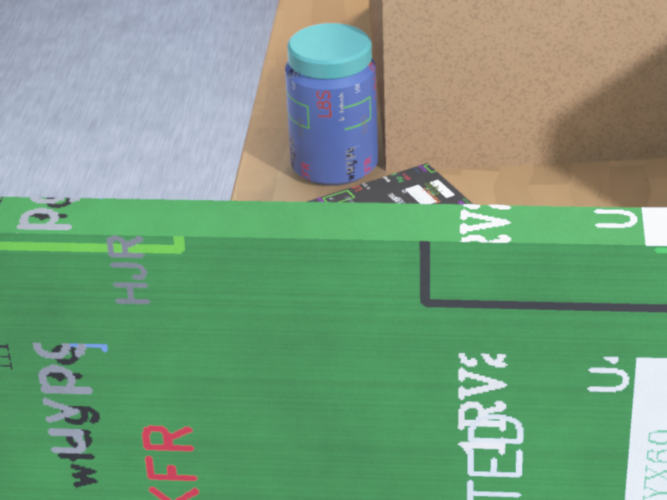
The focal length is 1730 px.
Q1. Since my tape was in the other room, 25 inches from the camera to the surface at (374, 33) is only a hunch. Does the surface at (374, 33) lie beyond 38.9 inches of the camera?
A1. yep

